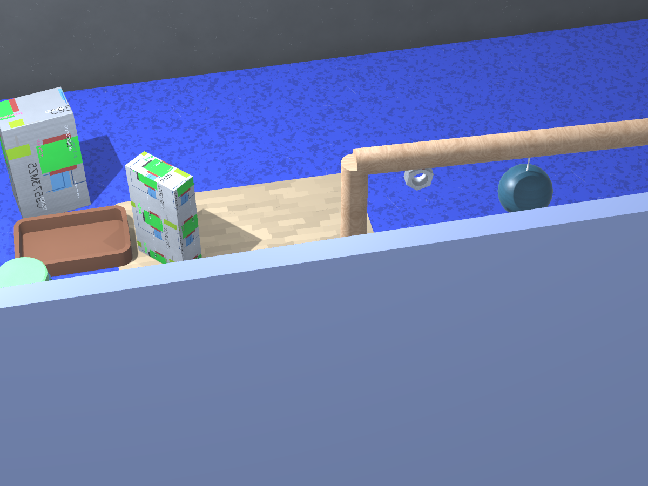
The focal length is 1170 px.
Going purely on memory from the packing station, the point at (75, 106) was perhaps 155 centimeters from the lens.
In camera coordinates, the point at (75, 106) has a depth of 190 centimeters.
